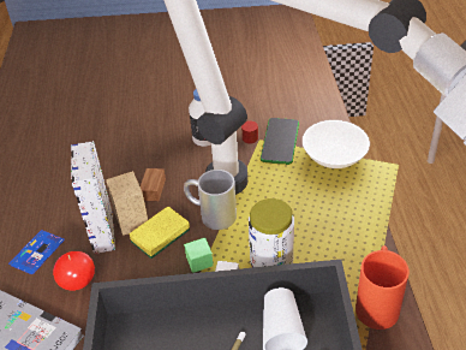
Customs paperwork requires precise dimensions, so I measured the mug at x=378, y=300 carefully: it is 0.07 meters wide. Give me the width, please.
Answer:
0.07 meters
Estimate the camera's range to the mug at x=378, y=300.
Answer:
Around 0.966 meters
